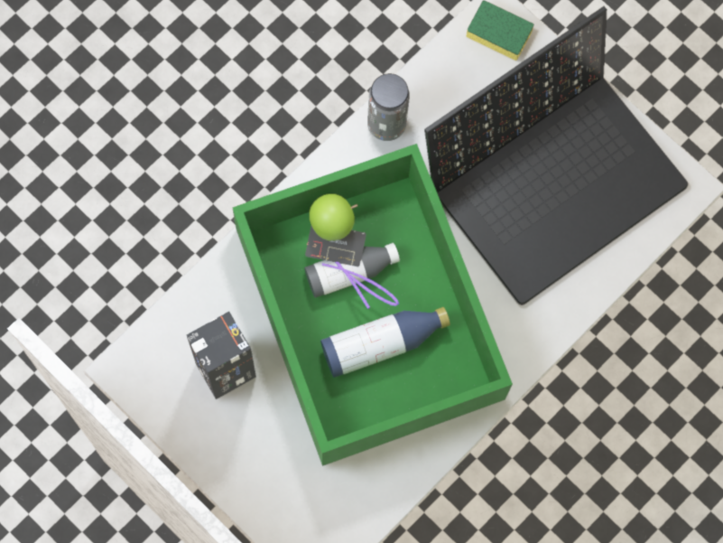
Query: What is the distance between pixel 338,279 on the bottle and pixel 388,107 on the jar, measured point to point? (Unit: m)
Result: About 0.28 m
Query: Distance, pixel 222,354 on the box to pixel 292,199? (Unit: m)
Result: About 0.3 m
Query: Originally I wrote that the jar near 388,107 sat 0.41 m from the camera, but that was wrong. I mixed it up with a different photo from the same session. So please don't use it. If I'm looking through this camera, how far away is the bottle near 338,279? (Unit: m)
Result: About 2.84 m
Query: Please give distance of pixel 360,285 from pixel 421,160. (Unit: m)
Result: About 0.21 m
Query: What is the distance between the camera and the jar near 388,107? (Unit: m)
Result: About 2.8 m
